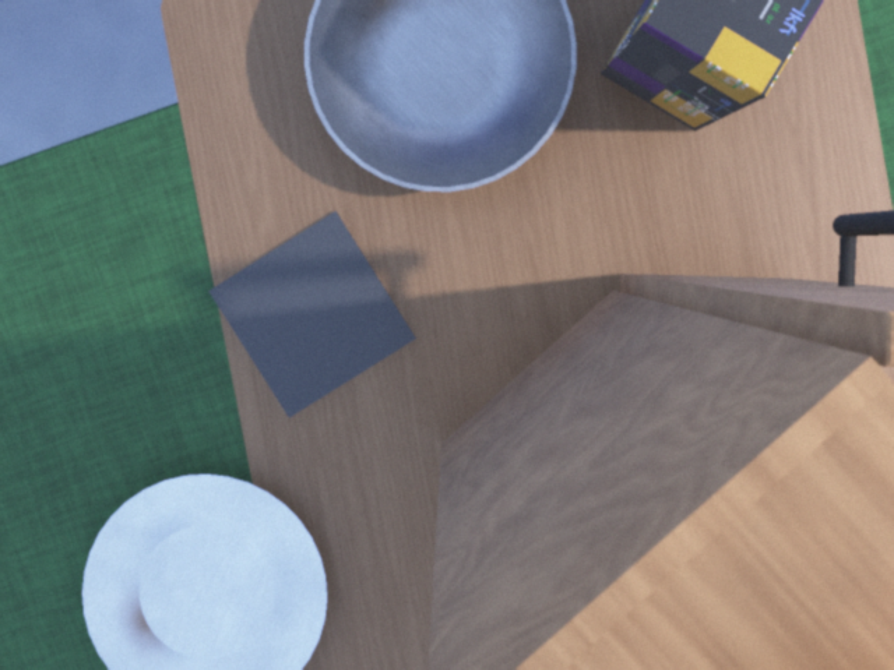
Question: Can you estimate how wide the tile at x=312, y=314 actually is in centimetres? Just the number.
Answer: 9.9

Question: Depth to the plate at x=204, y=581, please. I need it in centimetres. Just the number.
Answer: 99.5

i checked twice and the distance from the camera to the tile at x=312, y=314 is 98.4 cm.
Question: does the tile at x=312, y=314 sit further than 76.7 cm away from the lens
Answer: Yes

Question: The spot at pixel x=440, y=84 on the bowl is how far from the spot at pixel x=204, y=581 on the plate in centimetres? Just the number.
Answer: 36.5

